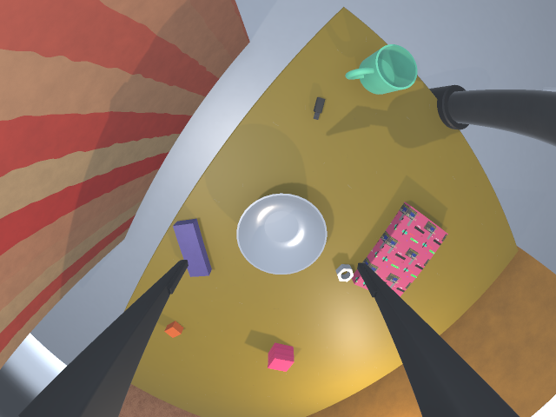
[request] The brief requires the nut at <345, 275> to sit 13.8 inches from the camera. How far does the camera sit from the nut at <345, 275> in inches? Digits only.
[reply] 18.9
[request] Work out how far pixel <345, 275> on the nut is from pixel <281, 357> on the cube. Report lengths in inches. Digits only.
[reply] 10.5
